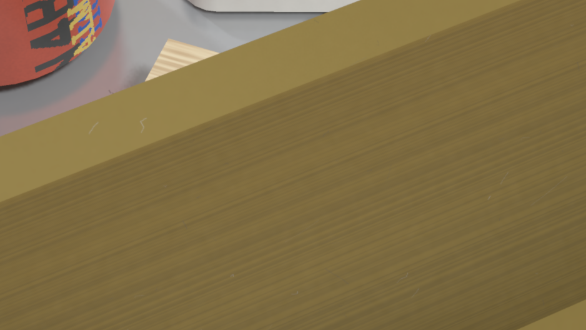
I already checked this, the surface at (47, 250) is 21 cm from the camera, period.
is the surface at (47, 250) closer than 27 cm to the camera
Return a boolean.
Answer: true
